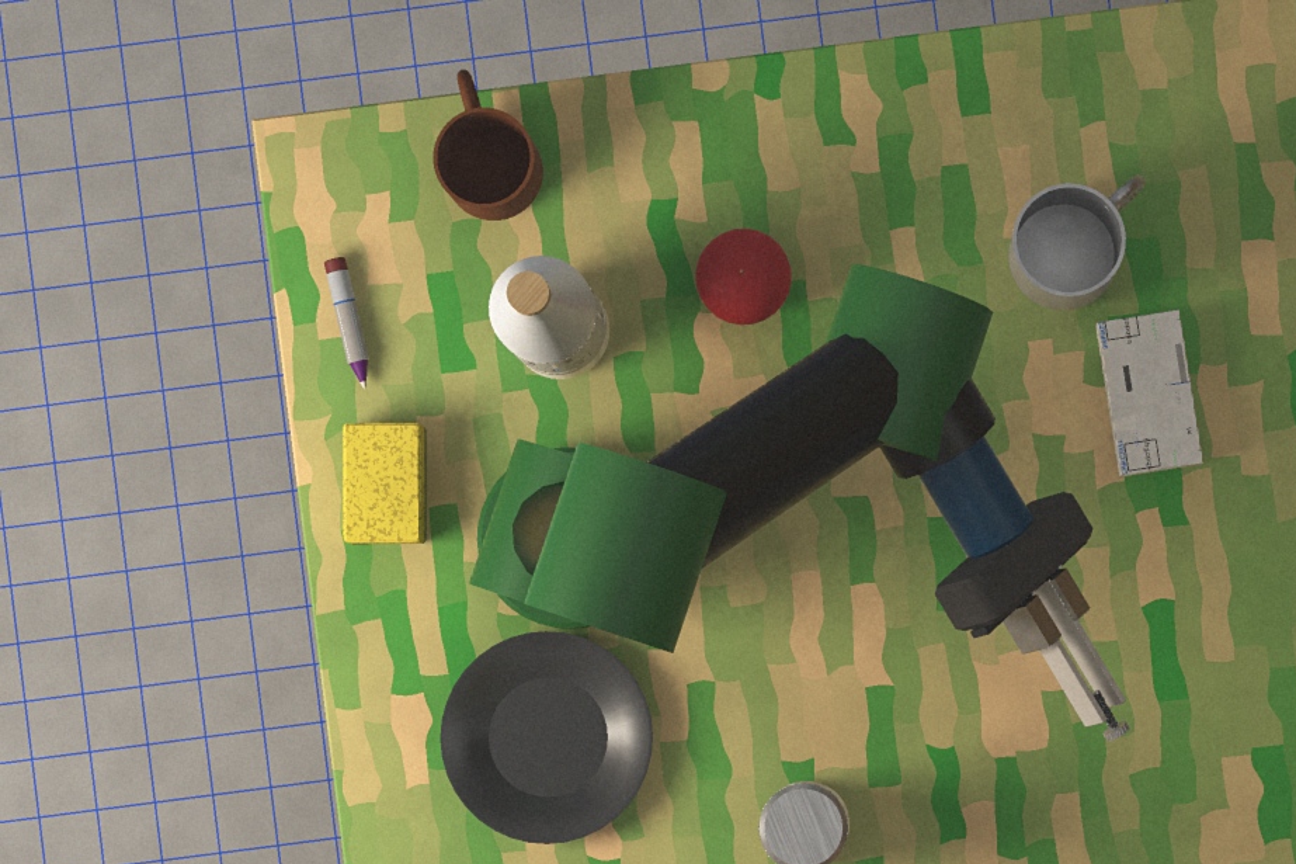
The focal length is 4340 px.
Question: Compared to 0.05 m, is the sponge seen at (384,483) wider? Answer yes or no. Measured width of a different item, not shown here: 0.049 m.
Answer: Yes

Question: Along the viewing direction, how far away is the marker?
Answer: 3.34 m

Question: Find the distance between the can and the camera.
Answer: 3.22 m

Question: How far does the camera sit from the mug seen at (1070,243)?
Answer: 3.35 m

